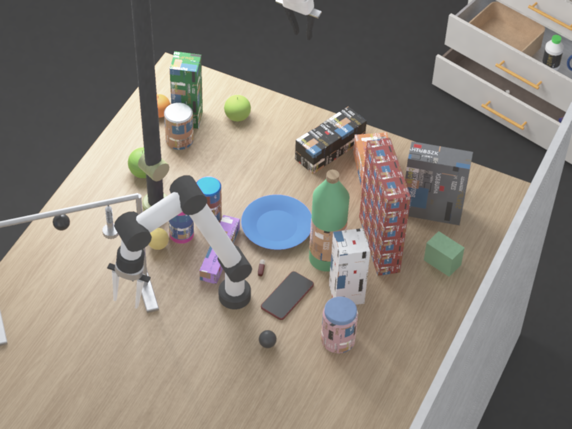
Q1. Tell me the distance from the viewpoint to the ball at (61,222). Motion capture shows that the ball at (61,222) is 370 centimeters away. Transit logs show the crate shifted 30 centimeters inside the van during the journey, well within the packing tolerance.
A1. 370 centimeters

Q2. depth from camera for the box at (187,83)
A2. About 429 centimeters

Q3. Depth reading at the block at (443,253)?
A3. About 404 centimeters

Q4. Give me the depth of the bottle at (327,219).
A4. About 391 centimeters

